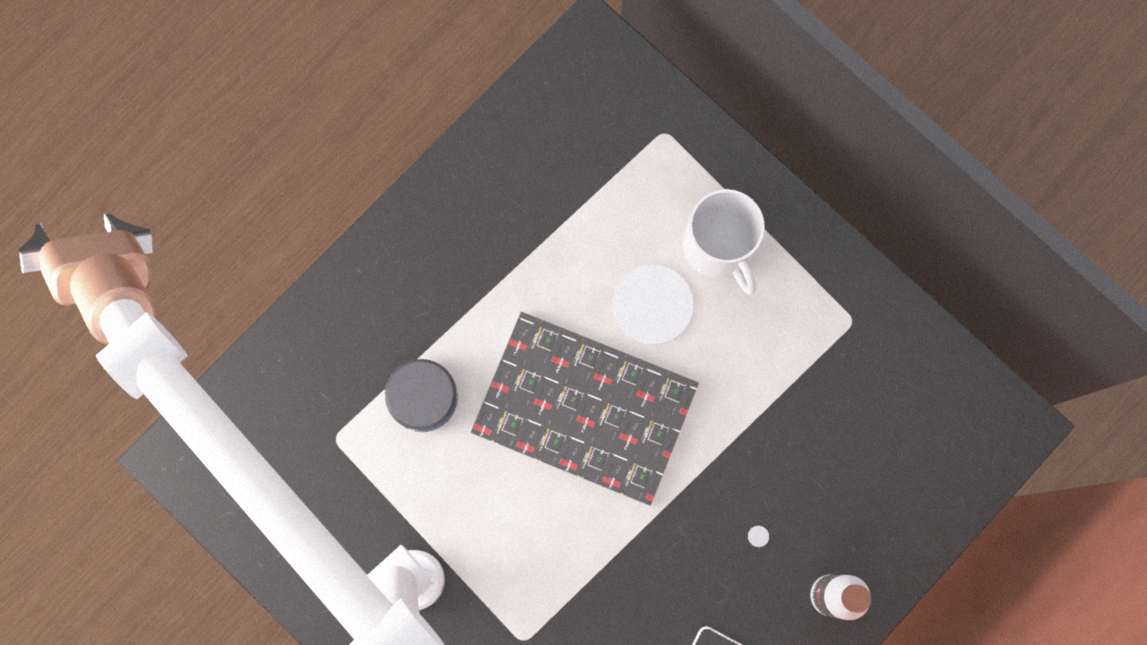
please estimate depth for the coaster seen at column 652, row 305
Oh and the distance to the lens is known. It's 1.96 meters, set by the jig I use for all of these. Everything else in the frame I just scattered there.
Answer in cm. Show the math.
Depth ~ 196.0 cm (given)
So the depth is 196.0 cm.
